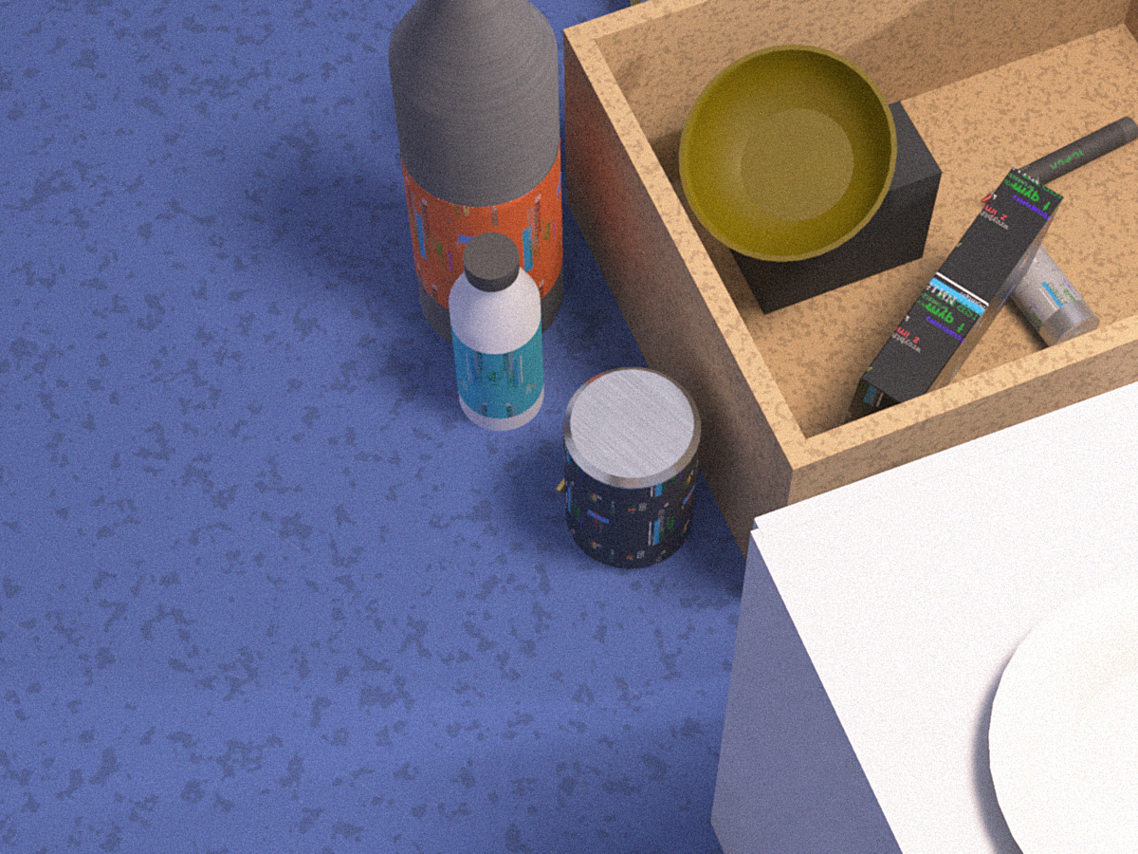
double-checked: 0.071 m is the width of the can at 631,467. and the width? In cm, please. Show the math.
Physical size = 7.1 cm (given)
There's nothing to calculate: the width is 7.1 cm.
